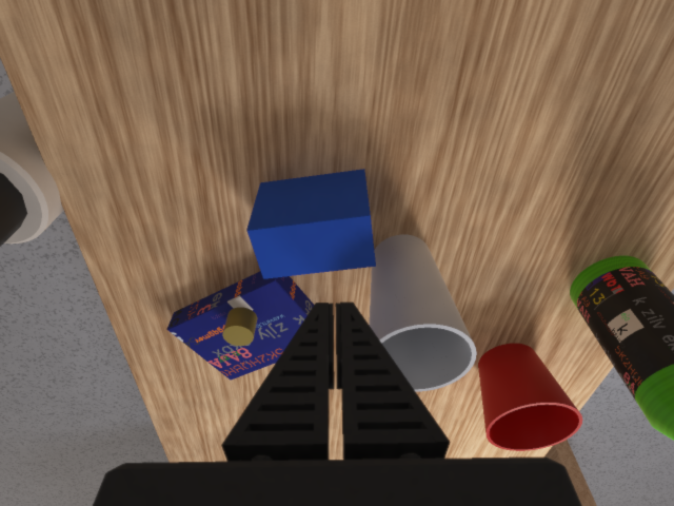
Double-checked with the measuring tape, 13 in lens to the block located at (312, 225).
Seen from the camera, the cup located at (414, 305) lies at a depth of 13 in.
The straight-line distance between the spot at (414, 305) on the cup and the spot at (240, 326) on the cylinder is 8 in.
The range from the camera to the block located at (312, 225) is 13 in.
